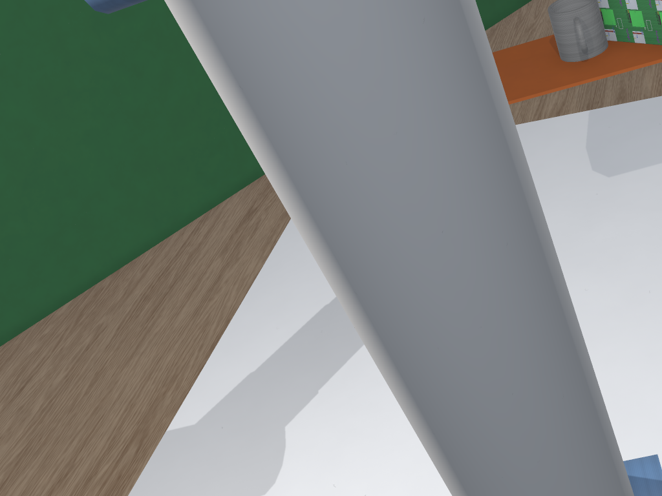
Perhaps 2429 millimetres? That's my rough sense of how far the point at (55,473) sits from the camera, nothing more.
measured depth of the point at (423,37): 172 millimetres
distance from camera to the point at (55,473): 2464 millimetres
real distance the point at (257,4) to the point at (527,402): 127 millimetres
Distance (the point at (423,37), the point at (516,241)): 59 millimetres
